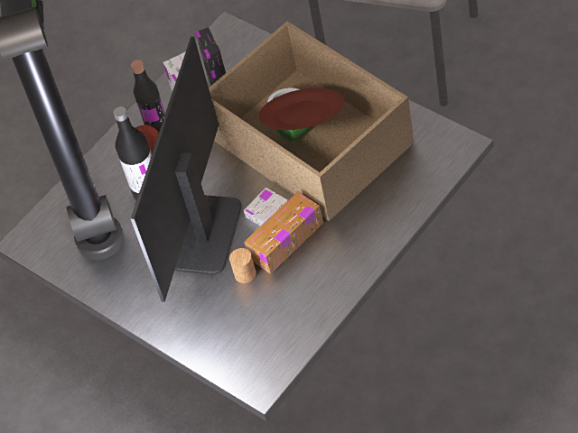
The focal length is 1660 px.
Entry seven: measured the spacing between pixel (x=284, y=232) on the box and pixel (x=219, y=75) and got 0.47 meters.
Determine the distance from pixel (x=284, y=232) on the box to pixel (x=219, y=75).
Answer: It comes to 0.47 meters.
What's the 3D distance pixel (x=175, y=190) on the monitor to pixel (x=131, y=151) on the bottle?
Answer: 0.19 meters
